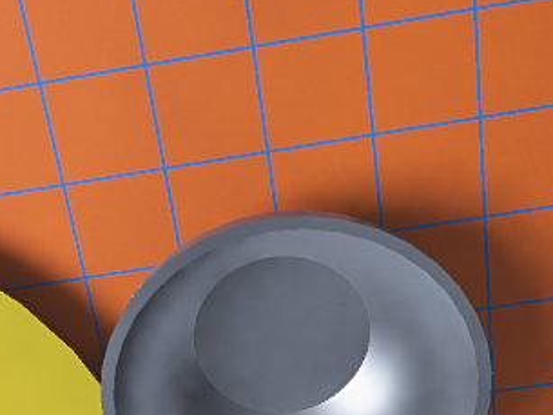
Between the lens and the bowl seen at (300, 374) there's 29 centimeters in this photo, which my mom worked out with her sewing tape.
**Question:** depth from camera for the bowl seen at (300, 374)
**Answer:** 29 centimeters

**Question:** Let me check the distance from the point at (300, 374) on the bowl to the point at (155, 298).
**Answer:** 6.9 centimeters

